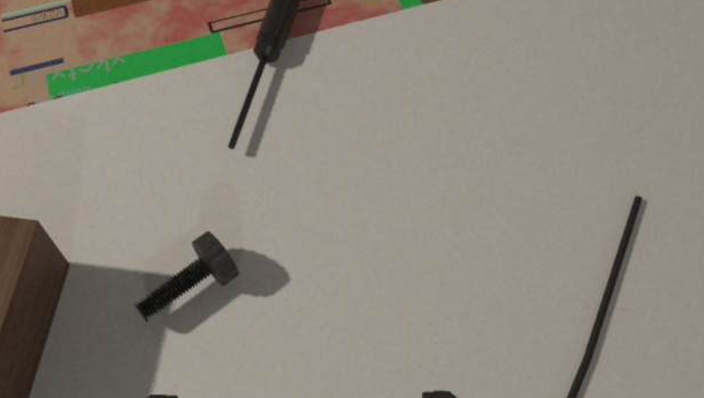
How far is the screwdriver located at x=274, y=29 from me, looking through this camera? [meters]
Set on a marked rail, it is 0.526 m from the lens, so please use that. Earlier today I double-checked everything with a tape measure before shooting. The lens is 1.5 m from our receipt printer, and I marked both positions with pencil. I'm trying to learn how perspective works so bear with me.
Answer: 0.526
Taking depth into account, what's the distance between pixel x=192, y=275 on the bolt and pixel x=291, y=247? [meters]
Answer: 0.068
